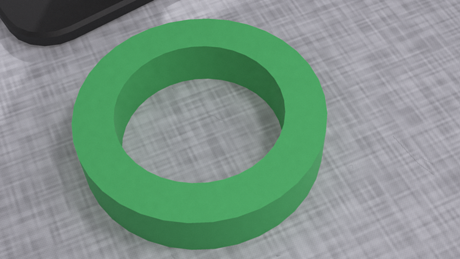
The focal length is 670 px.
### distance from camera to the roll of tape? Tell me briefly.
Depth: 27 cm.

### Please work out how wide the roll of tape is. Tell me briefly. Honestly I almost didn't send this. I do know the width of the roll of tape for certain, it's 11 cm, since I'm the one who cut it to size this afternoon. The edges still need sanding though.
11 cm, as you mentioned.

